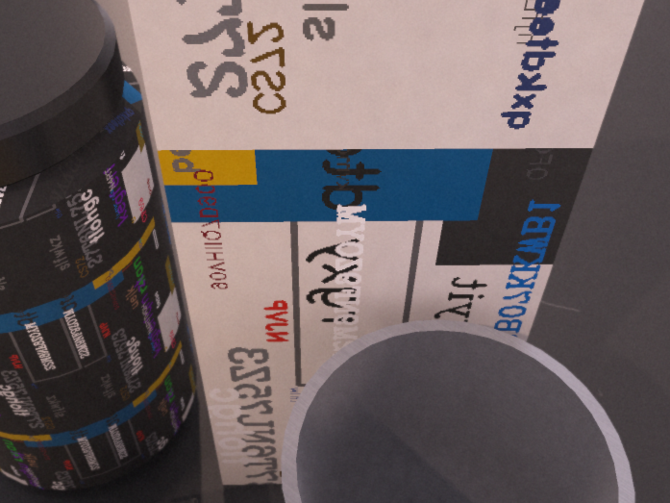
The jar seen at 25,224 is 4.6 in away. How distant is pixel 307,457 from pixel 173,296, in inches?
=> 2.3 in.
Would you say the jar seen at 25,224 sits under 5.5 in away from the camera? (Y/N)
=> Y.
